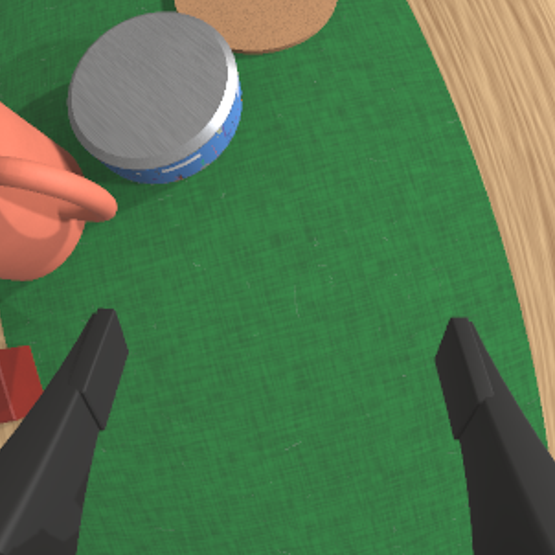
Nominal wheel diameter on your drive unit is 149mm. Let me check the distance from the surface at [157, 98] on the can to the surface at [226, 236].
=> 74mm
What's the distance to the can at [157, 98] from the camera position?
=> 190mm
